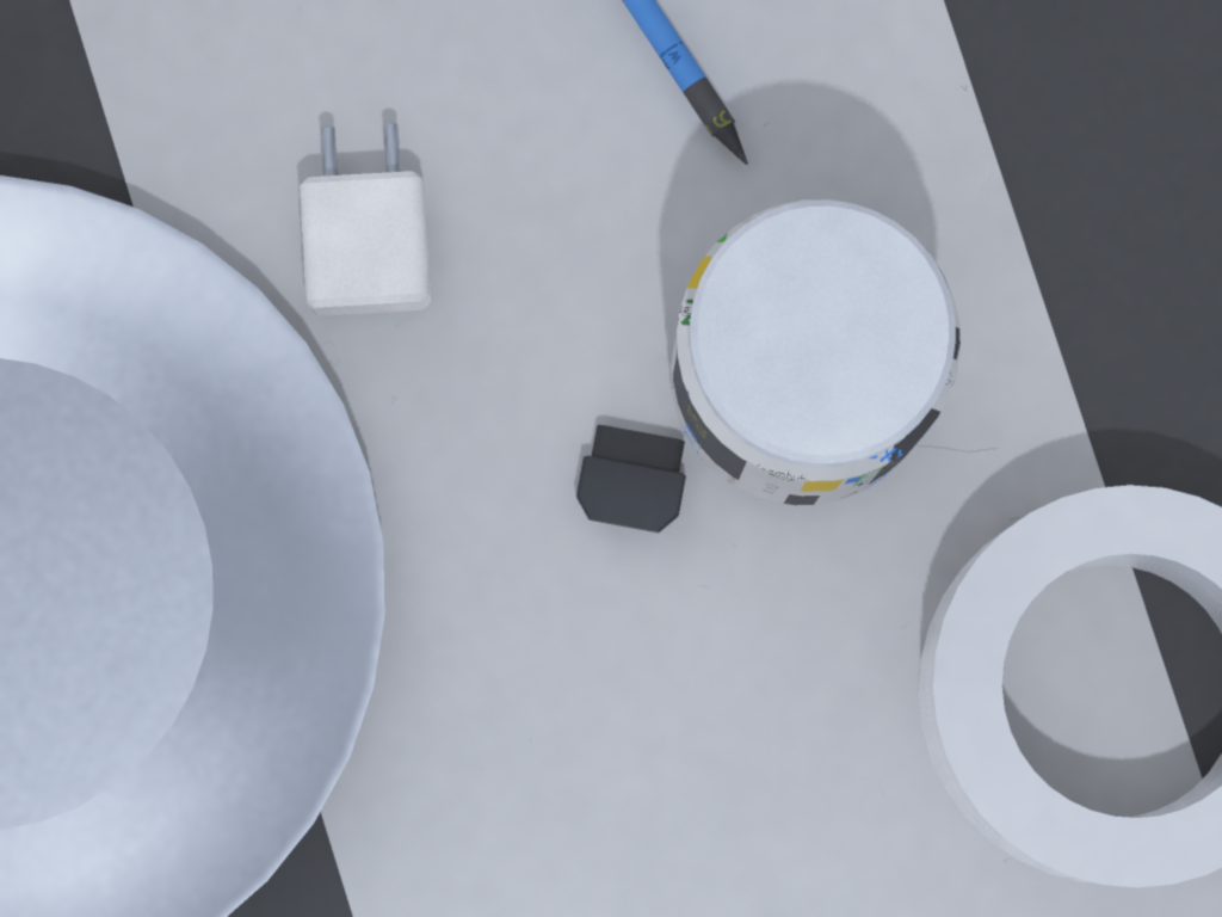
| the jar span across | 7.9 centimetres |
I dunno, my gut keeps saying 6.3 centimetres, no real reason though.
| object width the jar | 7.9 centimetres |
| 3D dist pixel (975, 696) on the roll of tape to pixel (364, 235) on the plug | 22.6 centimetres |
